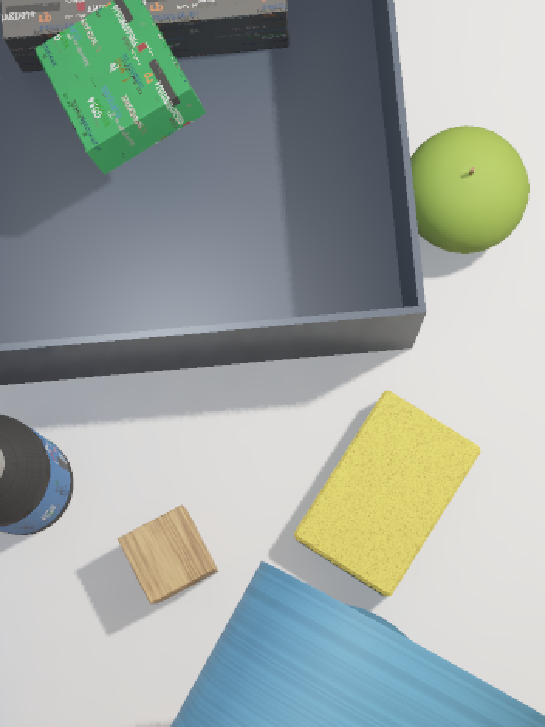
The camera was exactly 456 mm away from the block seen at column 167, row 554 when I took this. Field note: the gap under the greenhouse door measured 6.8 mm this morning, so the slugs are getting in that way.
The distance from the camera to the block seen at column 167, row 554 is 456 mm.
